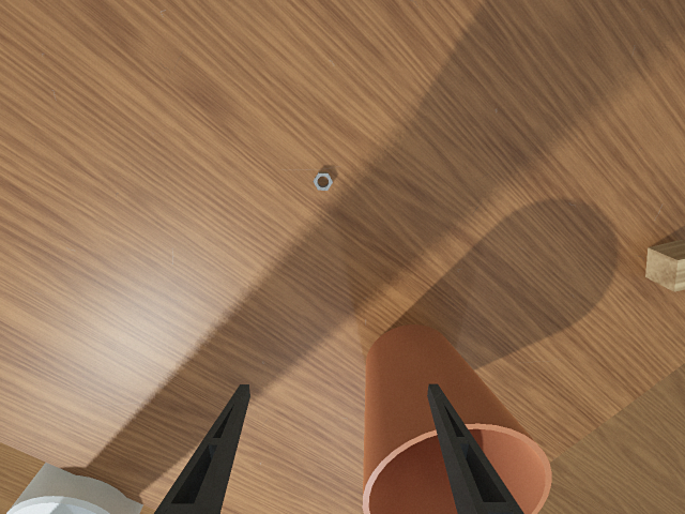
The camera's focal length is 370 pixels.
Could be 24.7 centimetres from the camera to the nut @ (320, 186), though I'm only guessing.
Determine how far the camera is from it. 21.2 centimetres
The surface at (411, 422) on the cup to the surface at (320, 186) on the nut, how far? 13.1 centimetres
